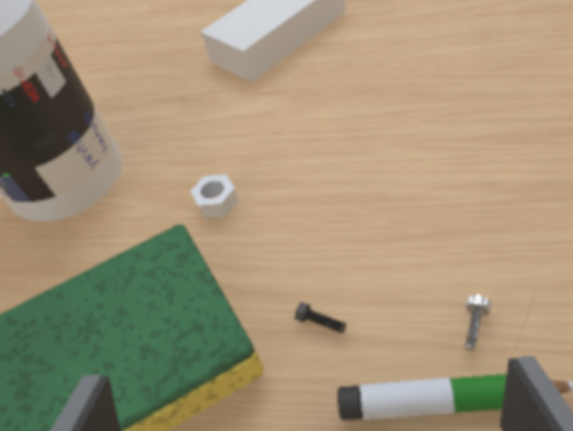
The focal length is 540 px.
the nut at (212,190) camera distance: 11 inches
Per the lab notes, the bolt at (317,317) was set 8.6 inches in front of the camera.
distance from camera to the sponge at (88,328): 8.4 inches
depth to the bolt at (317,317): 8.6 inches
